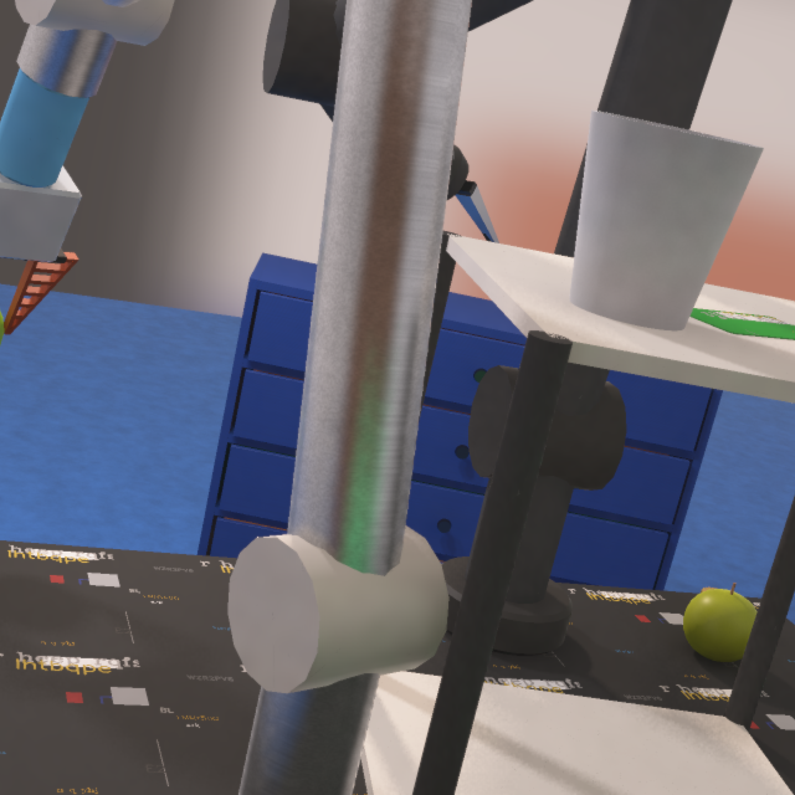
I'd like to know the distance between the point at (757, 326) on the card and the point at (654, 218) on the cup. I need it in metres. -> 0.134 m
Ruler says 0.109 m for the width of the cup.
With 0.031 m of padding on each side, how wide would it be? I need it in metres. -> 0.171 m
